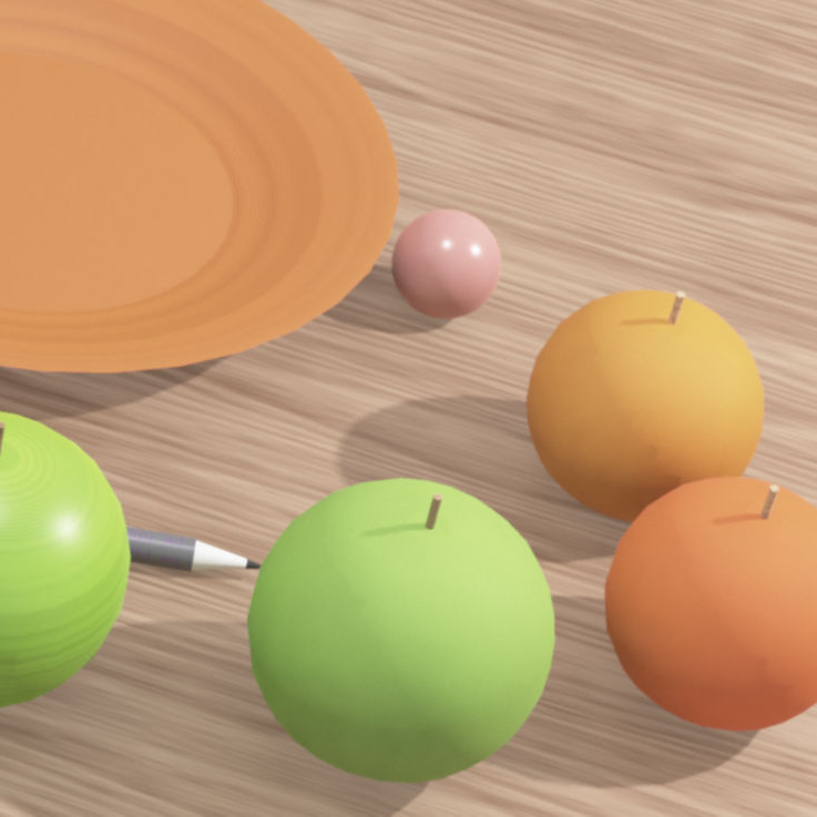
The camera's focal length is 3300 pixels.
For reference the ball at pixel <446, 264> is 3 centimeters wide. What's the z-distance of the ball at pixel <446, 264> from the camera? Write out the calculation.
Real size = 3.0 cm (as stated)
Edge pixels: (407, 302), (484, 225)
Apparent size = sqrt((484 - 407)^2 + (302 - 225)^2) = 109 px
Depth = focal length * real size / apparent size = 3300 * 3.0 / 109 = 90.8 cm
